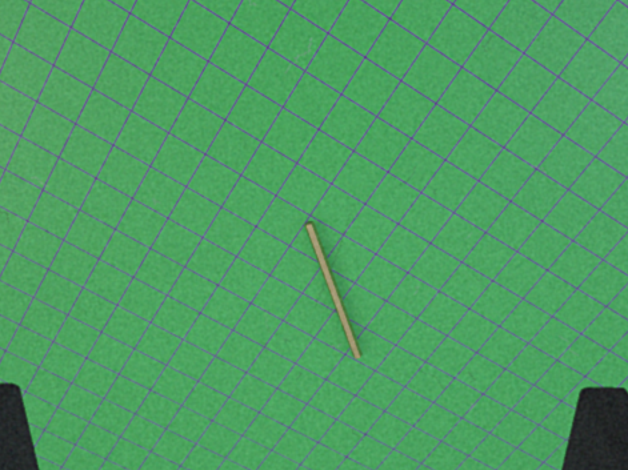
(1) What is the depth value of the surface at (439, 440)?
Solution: 249 millimeters.
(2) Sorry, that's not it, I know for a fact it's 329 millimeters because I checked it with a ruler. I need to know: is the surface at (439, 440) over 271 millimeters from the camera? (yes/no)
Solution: Yes.
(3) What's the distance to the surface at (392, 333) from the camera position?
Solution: 306 millimeters.
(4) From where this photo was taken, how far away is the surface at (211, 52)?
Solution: 258 millimeters.
